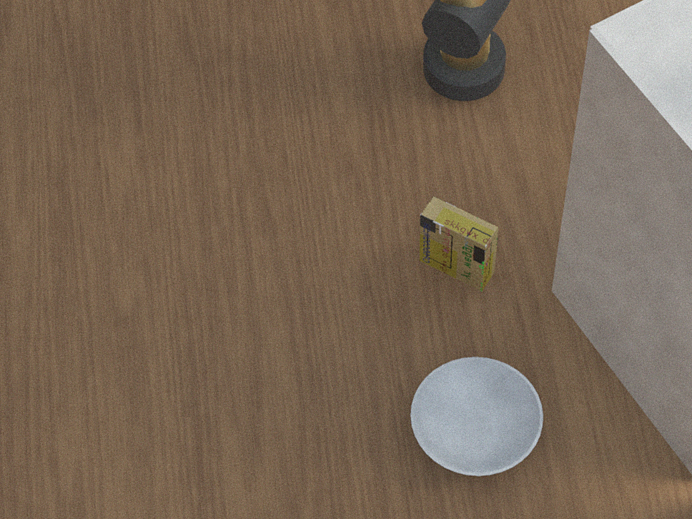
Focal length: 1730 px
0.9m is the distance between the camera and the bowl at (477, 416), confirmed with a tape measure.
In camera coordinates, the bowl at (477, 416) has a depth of 0.9m.
